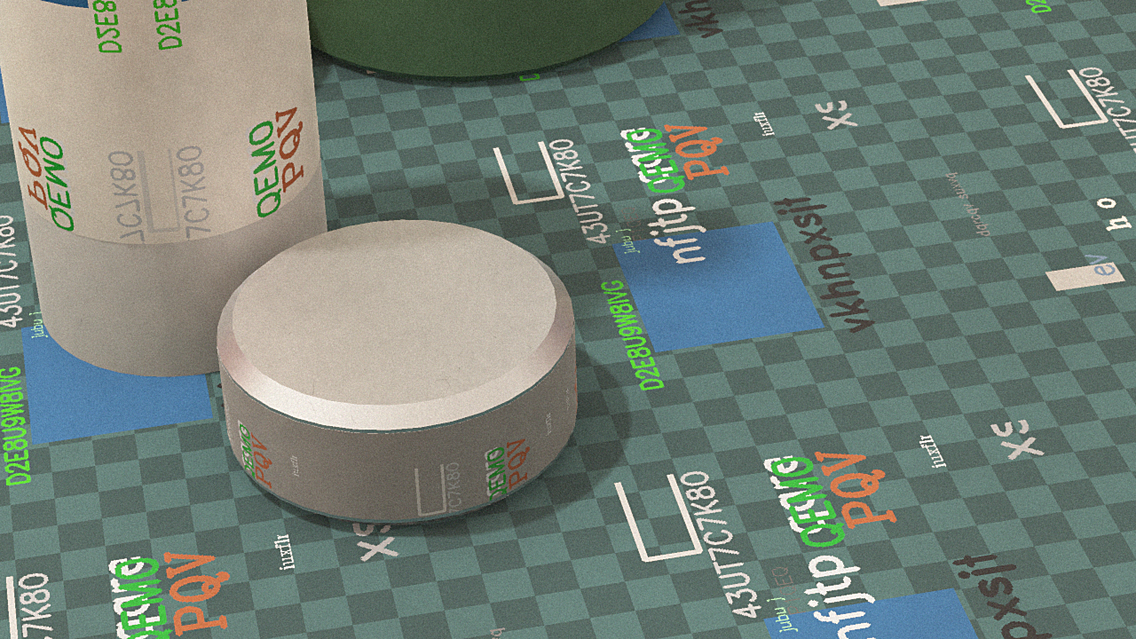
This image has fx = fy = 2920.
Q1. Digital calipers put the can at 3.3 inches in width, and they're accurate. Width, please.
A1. 3.3 inches

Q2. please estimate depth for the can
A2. 26.7 inches

